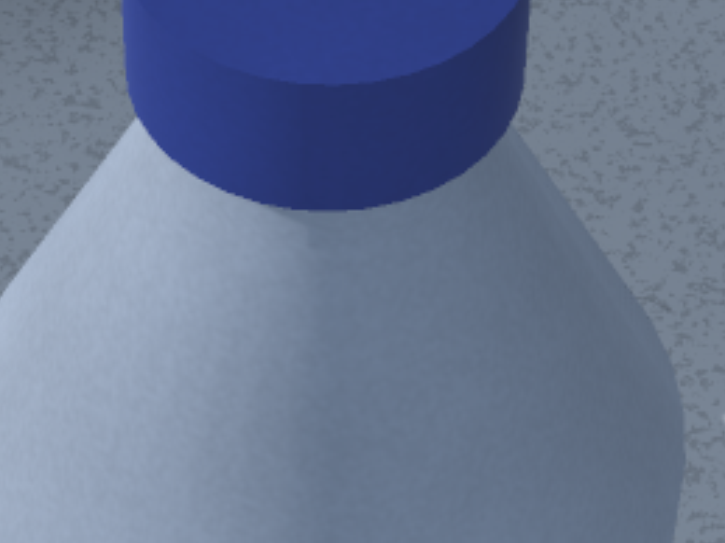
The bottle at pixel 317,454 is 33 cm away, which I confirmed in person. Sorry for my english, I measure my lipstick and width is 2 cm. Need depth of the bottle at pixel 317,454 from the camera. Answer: 33 cm.
